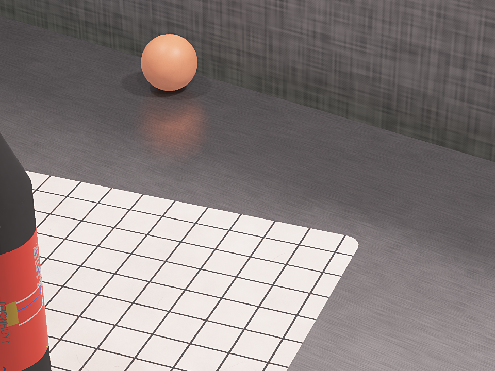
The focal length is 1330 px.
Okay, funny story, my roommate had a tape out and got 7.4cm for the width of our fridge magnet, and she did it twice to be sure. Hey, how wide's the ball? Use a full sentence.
The true width of the ball is 6cm.
